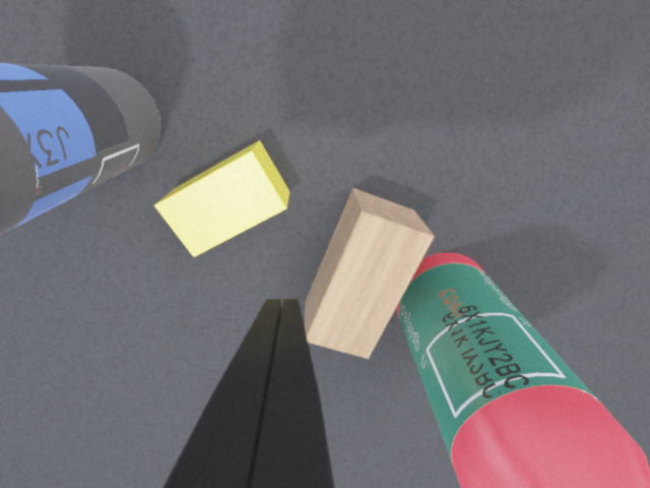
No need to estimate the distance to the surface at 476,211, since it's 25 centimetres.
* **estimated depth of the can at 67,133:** 13 centimetres
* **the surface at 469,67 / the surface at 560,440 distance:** 19 centimetres
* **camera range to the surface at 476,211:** 25 centimetres
